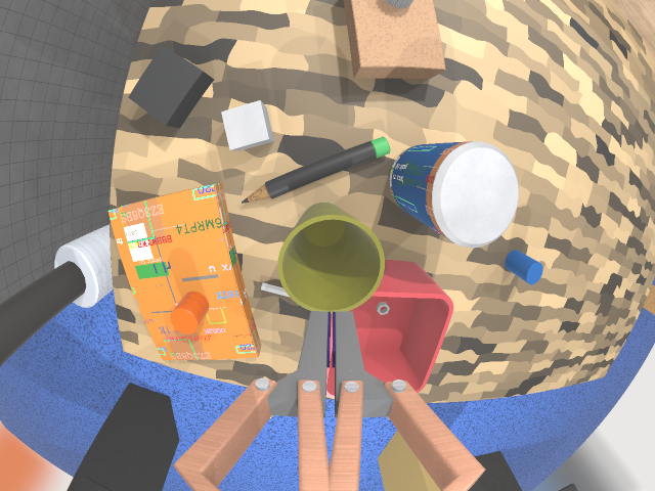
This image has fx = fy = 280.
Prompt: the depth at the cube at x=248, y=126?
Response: Approx. 8.4 inches

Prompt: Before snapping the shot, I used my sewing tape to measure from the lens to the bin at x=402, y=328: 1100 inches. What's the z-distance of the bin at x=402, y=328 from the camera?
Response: About 12.6 inches, going by the photo. Is 1100 inches a typo?

